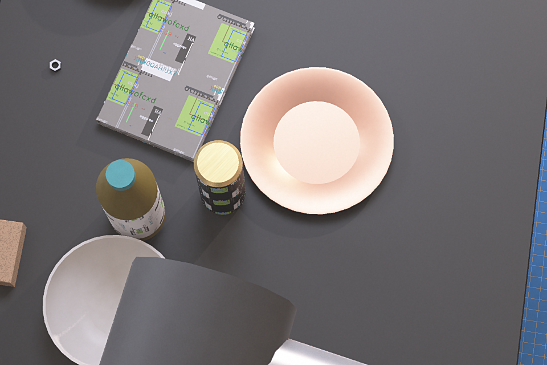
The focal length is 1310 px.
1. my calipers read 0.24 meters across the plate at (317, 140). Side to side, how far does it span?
0.24 meters
